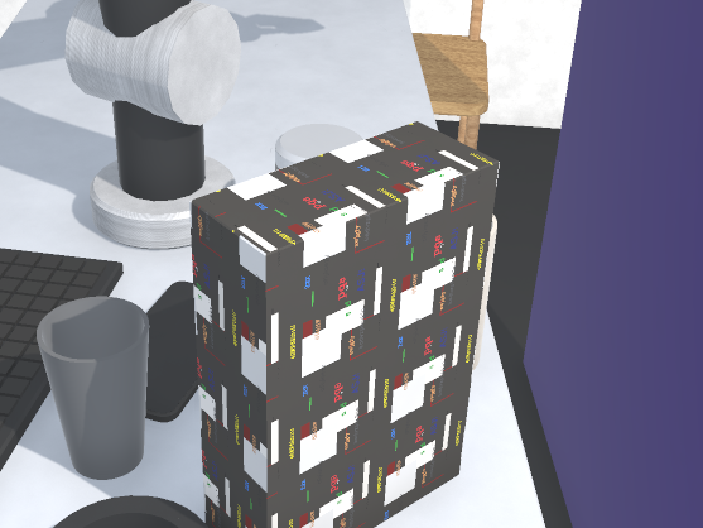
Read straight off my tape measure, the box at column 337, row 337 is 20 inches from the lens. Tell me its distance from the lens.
20 inches

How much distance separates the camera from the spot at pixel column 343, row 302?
19.6 inches

